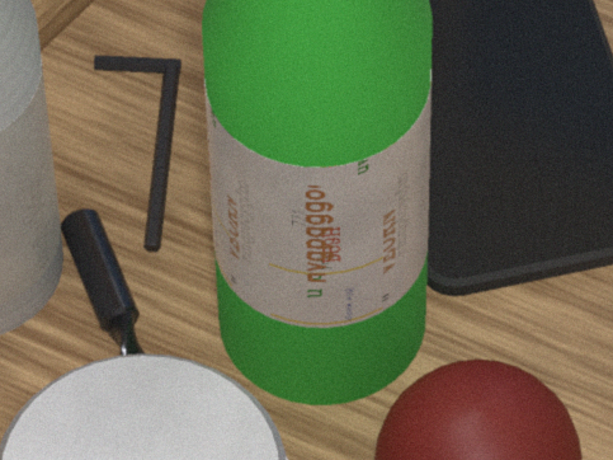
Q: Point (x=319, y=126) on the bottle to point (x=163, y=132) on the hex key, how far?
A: ~16.6 centimetres
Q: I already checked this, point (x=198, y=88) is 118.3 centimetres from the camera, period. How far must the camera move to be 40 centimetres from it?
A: 78.3 centimetres
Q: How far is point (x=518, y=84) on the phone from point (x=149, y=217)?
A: ~11.8 centimetres
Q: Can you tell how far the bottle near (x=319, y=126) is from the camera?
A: ~100.9 centimetres
